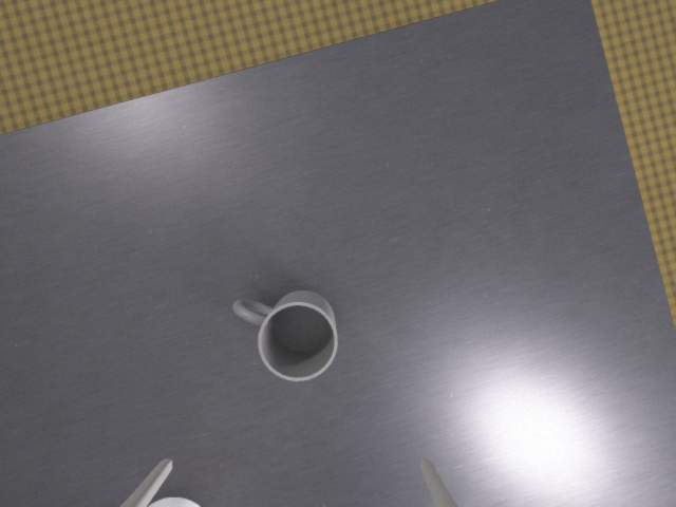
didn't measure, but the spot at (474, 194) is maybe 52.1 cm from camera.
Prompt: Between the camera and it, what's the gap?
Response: 45.4 cm

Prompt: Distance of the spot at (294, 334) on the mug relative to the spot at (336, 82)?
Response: 28.9 cm

